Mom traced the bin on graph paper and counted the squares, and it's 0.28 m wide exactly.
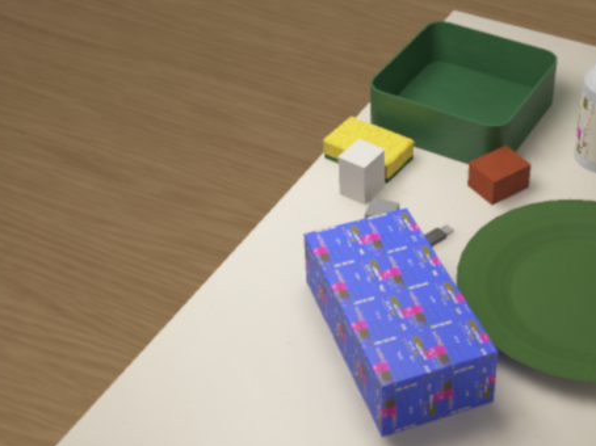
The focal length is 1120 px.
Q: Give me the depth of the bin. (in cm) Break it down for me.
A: Actual size = 28.0 cm (given)
Edges: (380, 70), (542, 116)
Apparent size = √((542 - 380)² + (116 - 70)²) = 168 px
Depth = focal length × actual size / apparent size = 1120 × 28.0 / 168 = 186.7 cm
